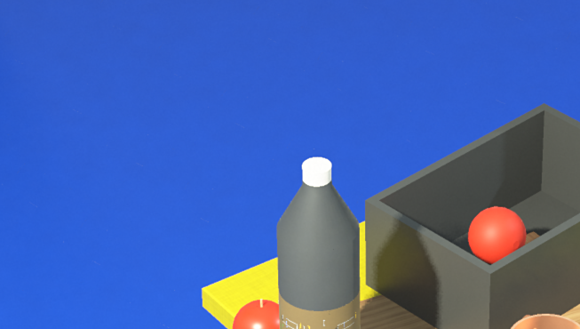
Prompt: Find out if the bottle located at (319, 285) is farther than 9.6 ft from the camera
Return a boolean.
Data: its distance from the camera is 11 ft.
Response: true

